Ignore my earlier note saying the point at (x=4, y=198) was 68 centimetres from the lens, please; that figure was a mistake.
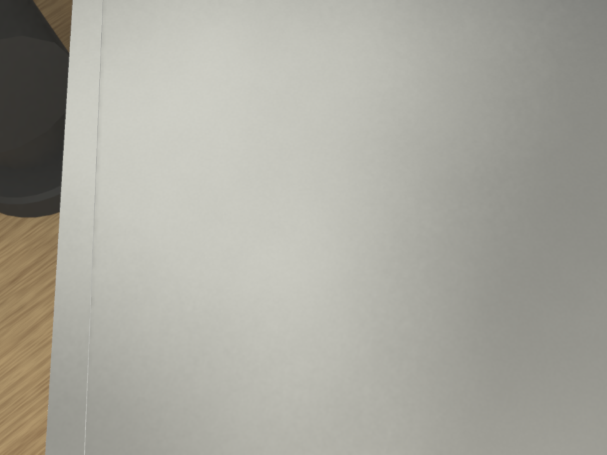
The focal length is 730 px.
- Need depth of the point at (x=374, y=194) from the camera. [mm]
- 178 mm
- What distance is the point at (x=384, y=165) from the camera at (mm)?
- 181 mm
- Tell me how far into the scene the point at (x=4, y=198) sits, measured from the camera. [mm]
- 587 mm
